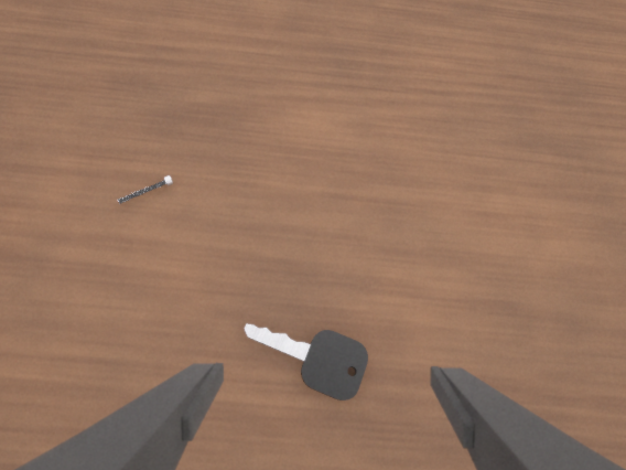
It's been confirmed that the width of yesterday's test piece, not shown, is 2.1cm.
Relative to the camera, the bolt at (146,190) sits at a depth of 21cm.
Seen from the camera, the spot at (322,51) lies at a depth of 26cm.
